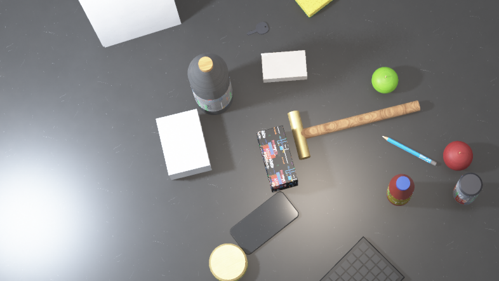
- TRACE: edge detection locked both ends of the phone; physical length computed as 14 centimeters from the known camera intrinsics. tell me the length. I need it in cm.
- 14 centimeters
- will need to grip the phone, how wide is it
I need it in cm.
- about 7 centimeters
